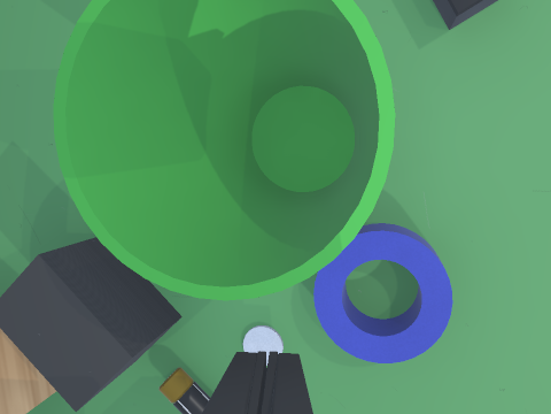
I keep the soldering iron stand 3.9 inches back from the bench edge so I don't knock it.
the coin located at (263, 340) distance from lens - 8.2 inches.
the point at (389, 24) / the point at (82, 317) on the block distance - 6.8 inches.
